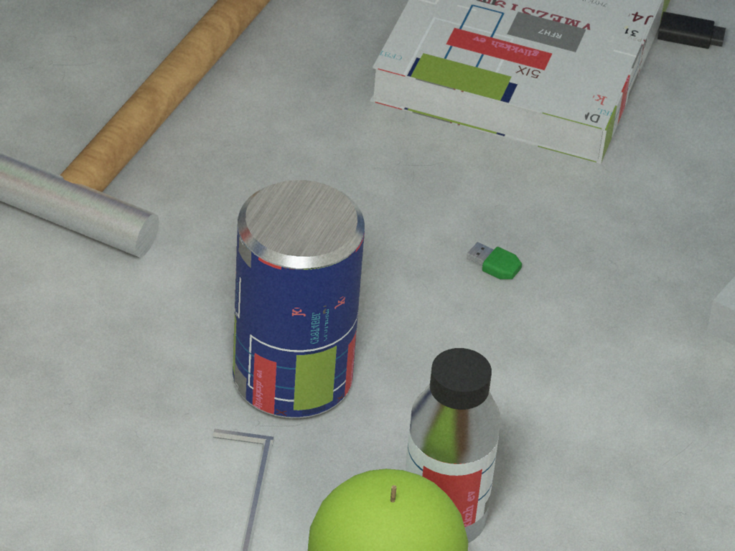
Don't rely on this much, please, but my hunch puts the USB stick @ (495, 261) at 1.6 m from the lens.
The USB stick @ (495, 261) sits 1.5 m from the camera.
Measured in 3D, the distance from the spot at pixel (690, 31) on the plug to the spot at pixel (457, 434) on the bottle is 0.45 m.
